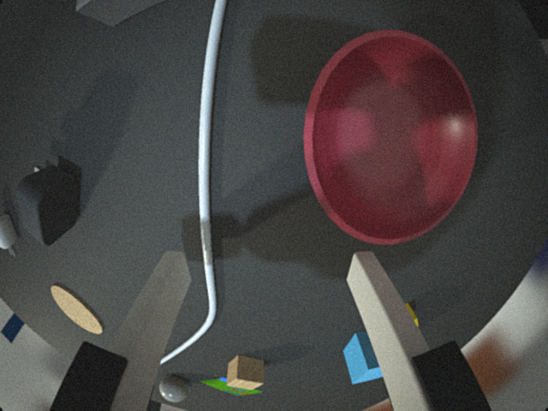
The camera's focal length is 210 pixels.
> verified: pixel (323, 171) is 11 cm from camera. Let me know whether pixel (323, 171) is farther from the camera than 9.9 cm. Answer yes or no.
yes
